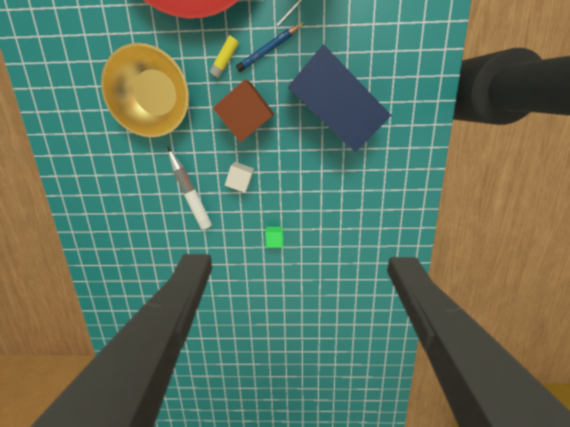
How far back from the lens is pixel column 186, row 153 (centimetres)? 43.9 cm.
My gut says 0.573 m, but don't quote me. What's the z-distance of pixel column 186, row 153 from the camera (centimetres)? 43.9 cm.
